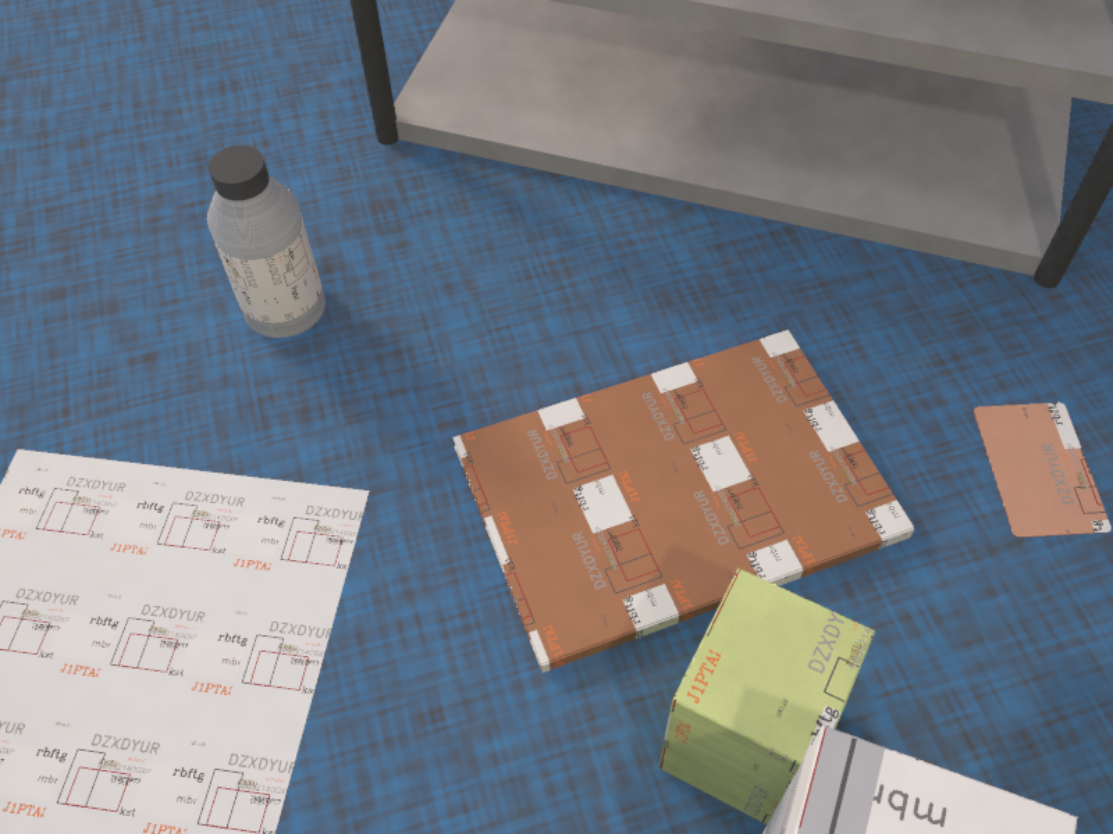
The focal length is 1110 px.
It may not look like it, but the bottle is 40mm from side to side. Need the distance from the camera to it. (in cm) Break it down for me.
Physical size = 4.0 cm (given)
Endpoints: (220, 254), (304, 226)
Size in the image = √((304 - 220)² + (254 - 226)²) = 89 px
Distance = focal length × physical size / size in the image = 1110 × 4.0 / 89 = 49.9 cm
